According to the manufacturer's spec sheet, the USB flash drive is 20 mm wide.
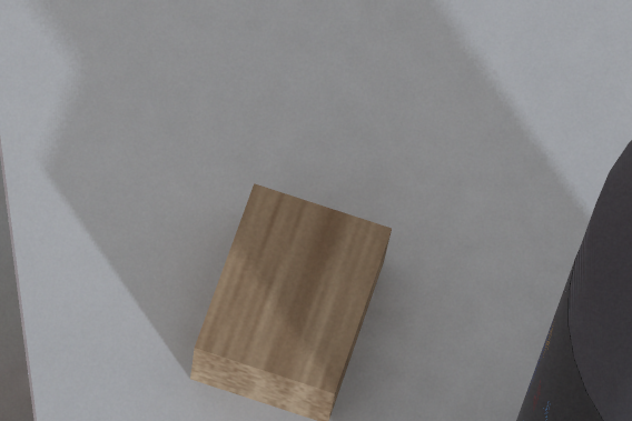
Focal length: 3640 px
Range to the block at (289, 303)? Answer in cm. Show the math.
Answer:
Actual size ≈ 2.5 cm
Endpoints: (219, 278), (360, 327)
Apparent size = √((360 − 219)² + (327 − 278)²) = 149 px
Depth = focal length × actual size / apparent size = 3640 × 2.5 / 149 = 61.1 cm
